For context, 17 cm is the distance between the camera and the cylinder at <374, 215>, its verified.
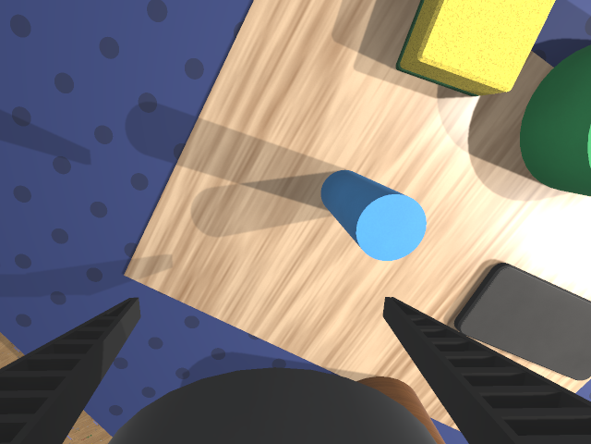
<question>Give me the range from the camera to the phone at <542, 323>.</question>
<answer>approximately 32.3 cm</answer>
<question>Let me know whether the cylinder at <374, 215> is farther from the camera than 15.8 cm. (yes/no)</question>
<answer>yes</answer>
